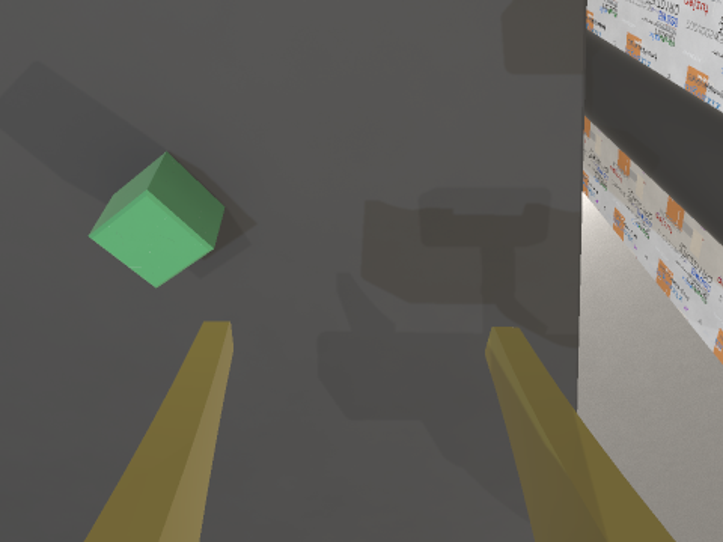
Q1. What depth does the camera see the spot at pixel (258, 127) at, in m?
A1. 0.208 m

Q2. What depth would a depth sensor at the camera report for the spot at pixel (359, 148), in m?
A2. 0.218 m

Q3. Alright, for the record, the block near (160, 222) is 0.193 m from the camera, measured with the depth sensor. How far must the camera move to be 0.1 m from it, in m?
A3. 0.093 m

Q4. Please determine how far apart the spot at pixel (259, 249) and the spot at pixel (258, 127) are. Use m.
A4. 0.063 m

